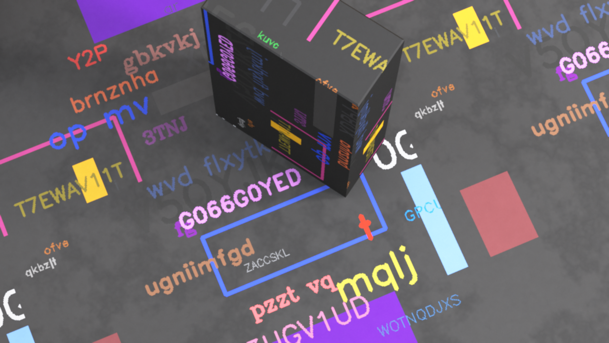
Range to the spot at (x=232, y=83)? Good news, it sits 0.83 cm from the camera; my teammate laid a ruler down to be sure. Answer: I think there's been a mix-up: it looks like 0.827 meters, not 0.83 cm.
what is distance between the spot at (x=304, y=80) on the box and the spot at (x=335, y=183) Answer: 0.142 meters
